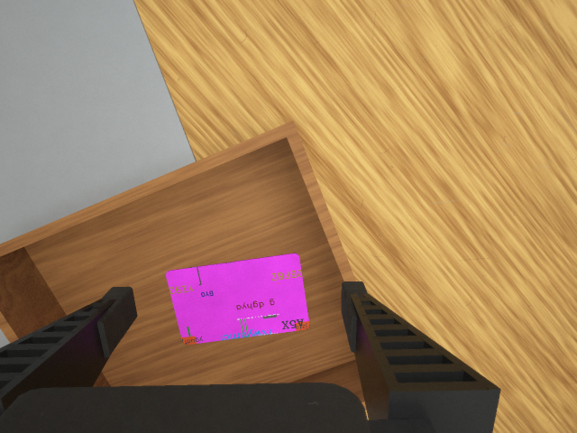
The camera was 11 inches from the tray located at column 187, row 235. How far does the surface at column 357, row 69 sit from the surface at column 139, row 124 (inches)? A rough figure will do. Approx. 6 inches.
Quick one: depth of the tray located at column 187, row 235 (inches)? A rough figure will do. 11 inches.
